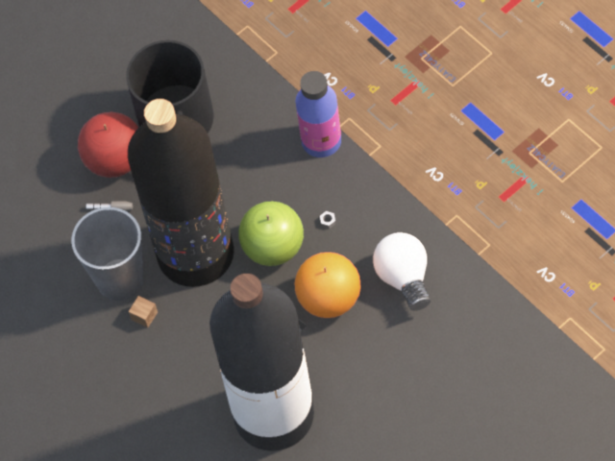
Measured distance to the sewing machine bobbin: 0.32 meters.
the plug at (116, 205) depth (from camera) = 2.55 meters
